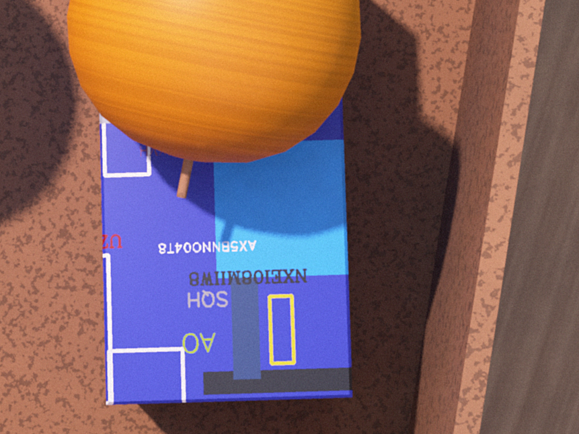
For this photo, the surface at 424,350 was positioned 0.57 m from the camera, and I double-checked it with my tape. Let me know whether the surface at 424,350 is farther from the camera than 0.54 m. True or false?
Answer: True.
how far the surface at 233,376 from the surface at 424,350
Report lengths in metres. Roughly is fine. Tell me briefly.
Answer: It comes to 0.1 m.
